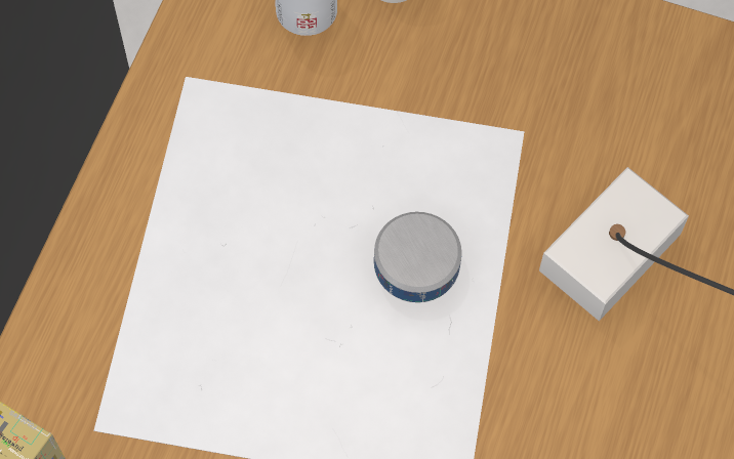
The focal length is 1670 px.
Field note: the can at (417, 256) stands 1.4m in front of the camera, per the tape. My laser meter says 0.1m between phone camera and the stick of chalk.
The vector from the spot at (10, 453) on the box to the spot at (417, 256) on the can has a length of 0.4m.
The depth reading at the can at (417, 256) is 1.4m.
